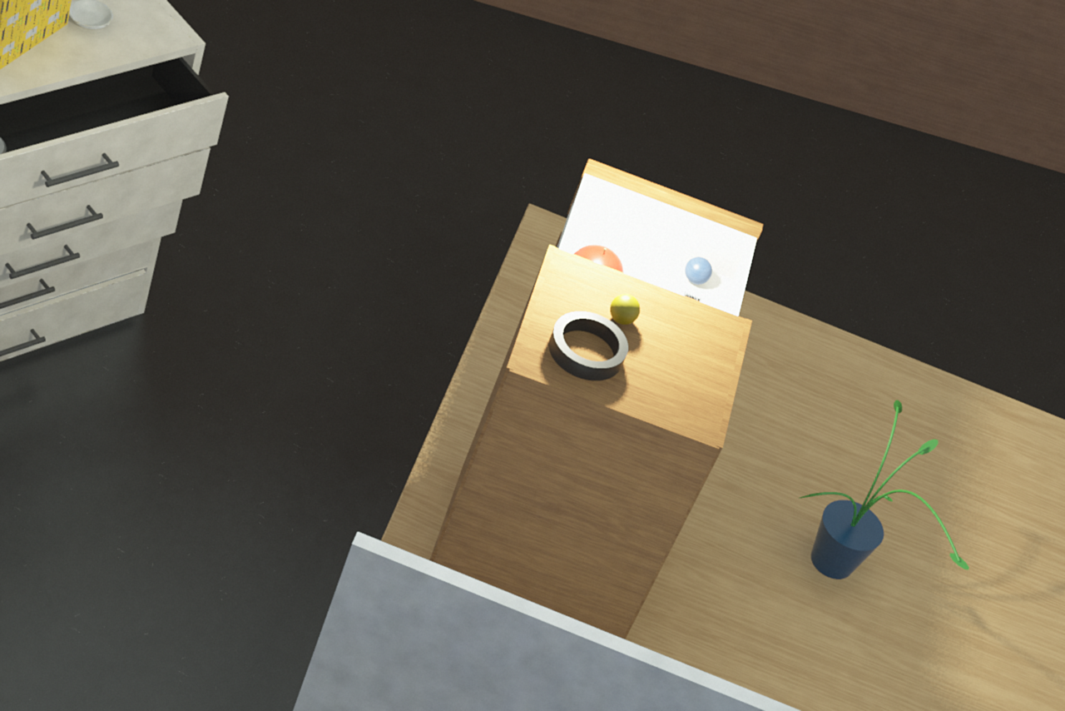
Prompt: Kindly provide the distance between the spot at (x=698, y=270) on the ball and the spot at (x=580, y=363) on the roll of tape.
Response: 1.3 feet

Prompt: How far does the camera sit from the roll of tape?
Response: 9.3 feet

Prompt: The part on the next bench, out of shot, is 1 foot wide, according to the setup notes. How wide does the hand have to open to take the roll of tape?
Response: 0.3 feet

